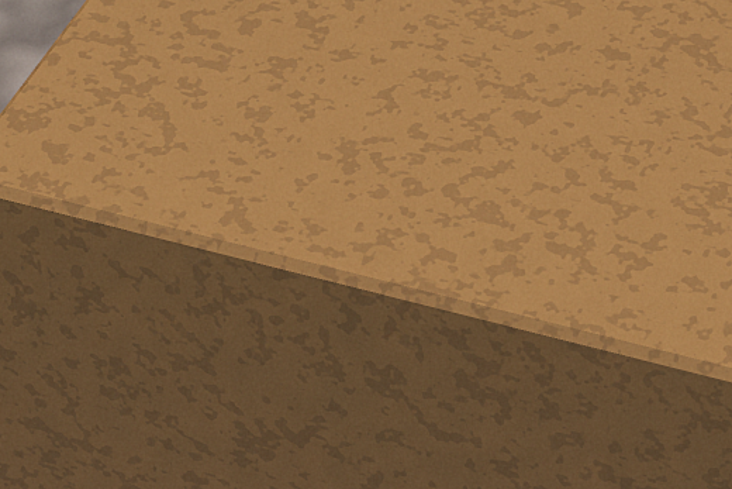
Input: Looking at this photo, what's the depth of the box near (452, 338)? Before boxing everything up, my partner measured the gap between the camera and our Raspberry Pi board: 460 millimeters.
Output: 248 millimeters.
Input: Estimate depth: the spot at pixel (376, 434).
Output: 258 millimeters.
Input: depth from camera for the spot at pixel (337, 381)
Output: 256 millimeters.
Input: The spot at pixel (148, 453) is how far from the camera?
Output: 271 millimeters.
